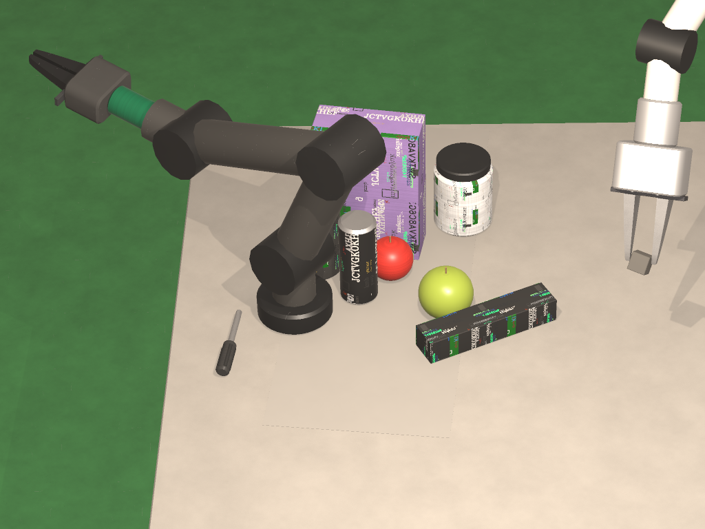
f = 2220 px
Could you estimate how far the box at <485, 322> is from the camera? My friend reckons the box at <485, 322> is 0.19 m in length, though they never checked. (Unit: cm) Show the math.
True span ≈ 20.3 cm
Edge pixels: (418, 346), (555, 298)
Span in the image = √((555 - 418)² + (346 - 298)²) = 145 px
Depth = focal length × true span / span in the image = 2220 × 20.3 / 145 = 310.8 cm
